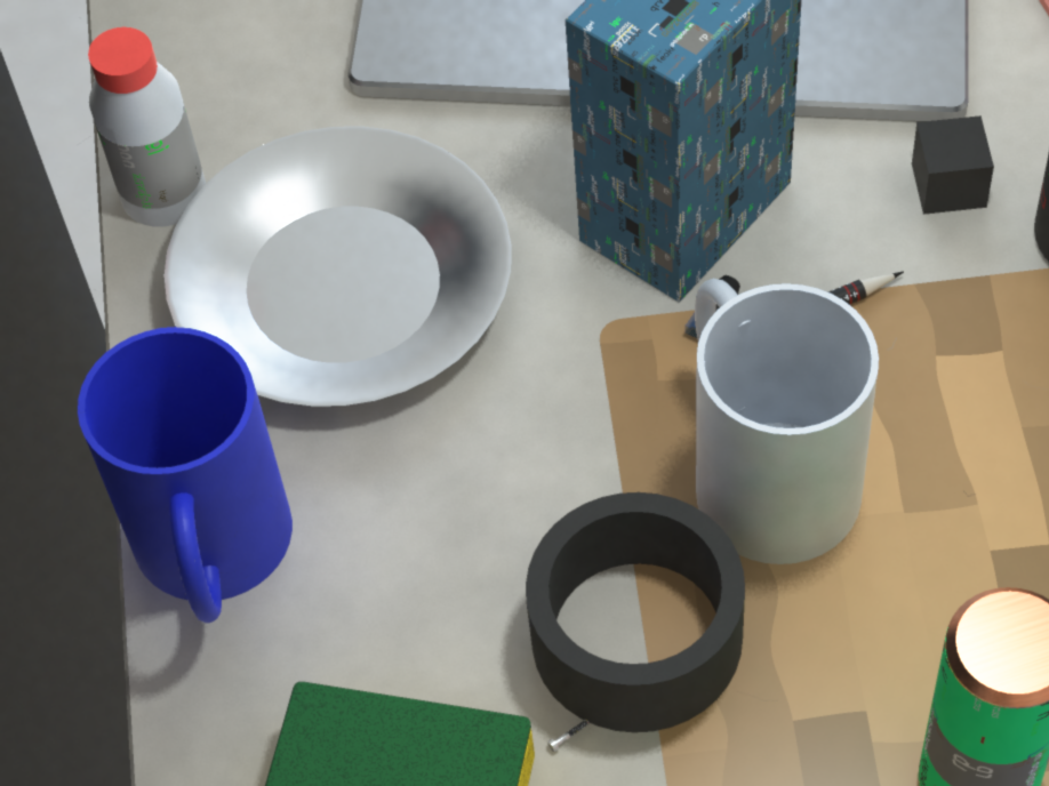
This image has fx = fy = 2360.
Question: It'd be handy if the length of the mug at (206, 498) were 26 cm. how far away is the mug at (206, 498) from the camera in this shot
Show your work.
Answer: True size ~ 13.2 cm
Opposite edges: (138, 333), (245, 592)
Size in the image = sqrt((245 - 138)**2 + (592 - 333)**2) = 280 px
Depth = focal length * true size / size in the image = 2360 * 13.2 / 280 = 111.3 cm
